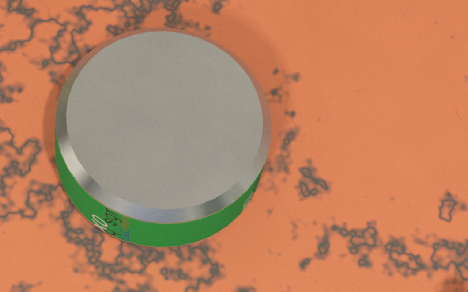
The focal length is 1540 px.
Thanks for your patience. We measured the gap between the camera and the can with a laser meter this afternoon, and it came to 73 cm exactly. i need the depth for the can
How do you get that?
Distance ≈ 73.0 cm (given)
Answer: 73.0 cm
